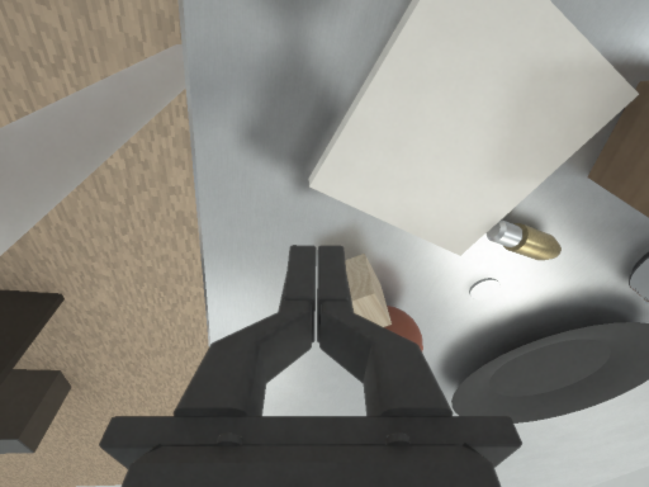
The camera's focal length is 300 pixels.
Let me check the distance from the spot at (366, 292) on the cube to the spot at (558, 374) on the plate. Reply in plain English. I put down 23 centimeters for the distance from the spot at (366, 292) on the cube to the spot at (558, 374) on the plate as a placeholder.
Roughly 24.1 centimeters in a straight line.
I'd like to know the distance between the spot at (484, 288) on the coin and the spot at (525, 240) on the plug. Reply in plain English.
It comes to 4.9 centimeters.
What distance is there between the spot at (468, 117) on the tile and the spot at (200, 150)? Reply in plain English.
It comes to 10.4 centimeters.
